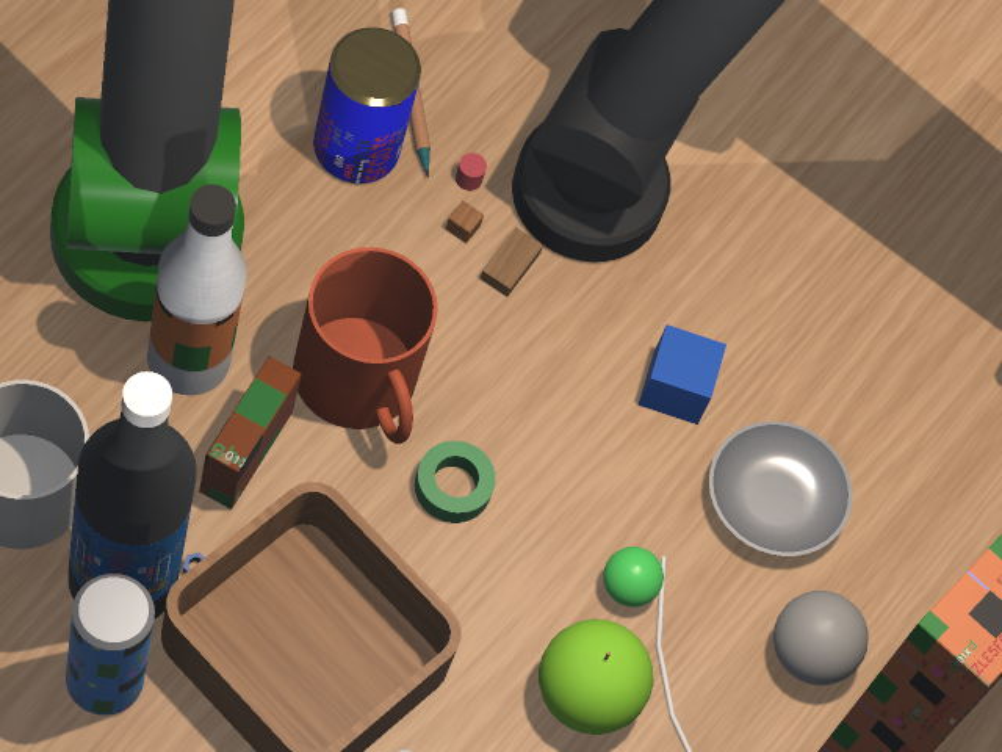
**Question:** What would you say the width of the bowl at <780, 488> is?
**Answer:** Somewhere near 0.1m.

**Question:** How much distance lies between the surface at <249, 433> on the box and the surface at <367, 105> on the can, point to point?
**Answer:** Roughly 0.25m in a straight line.

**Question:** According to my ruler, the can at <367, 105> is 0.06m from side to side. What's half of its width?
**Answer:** That would be 0.03m.

